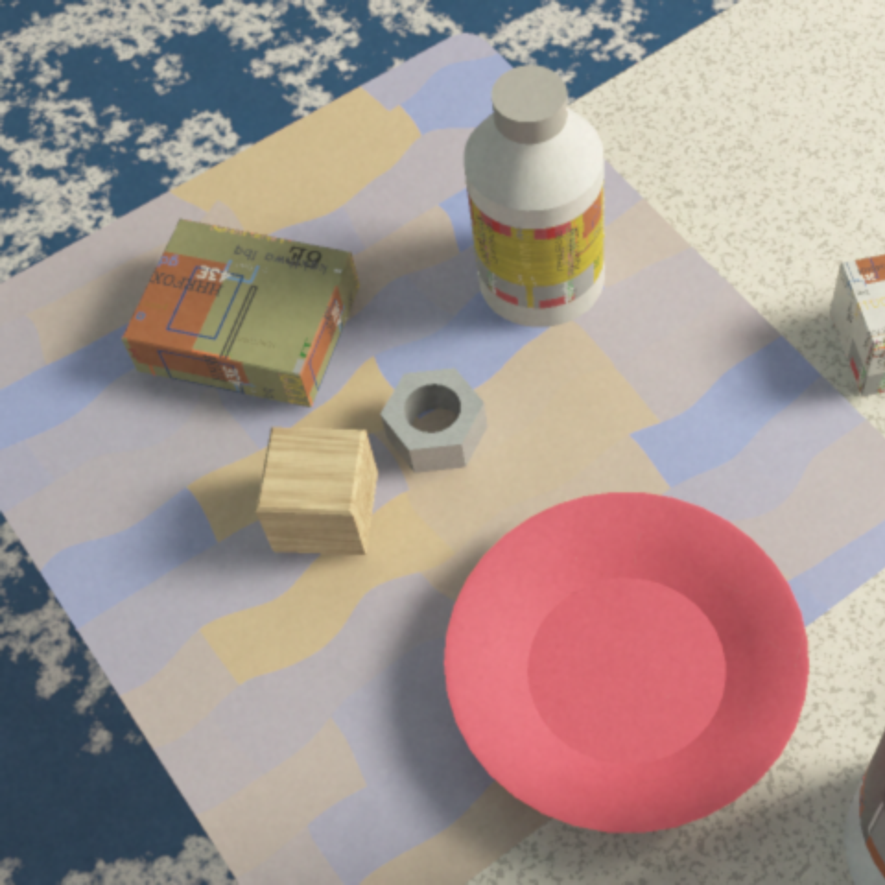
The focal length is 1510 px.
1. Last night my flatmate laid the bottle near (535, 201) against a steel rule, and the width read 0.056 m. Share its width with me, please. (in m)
0.056 m
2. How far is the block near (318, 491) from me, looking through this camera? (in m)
0.6 m
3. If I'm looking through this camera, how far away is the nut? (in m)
0.655 m
